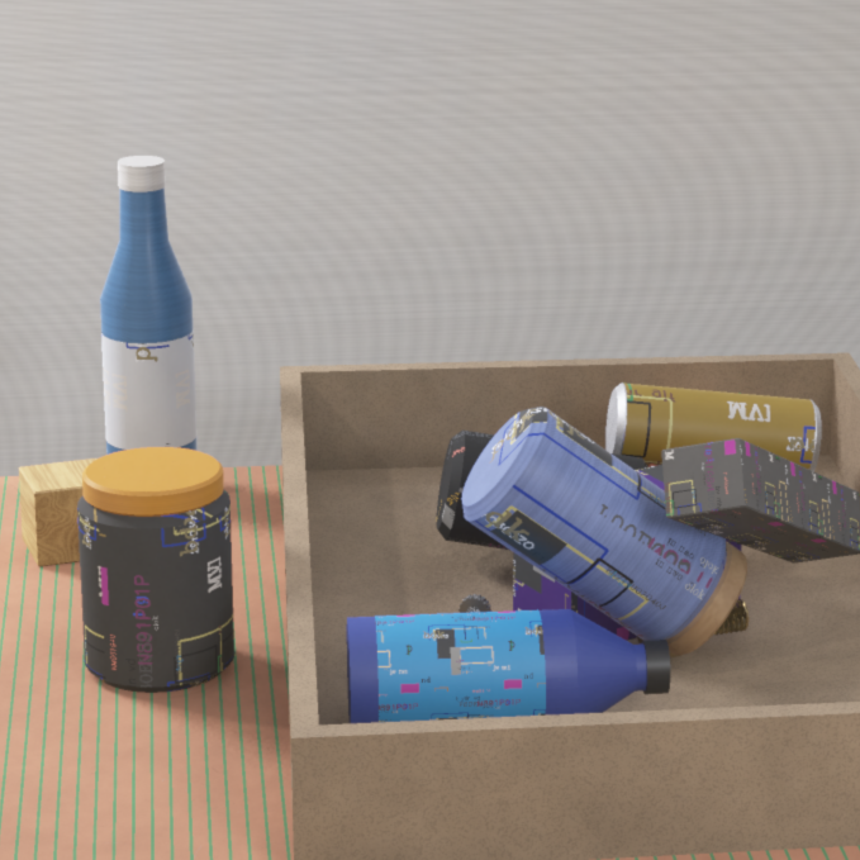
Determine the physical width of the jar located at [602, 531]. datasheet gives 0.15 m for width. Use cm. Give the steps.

Physical span = 15.0 cm (as stated)
No estimate is needed, so the answer is 15.0 cm.
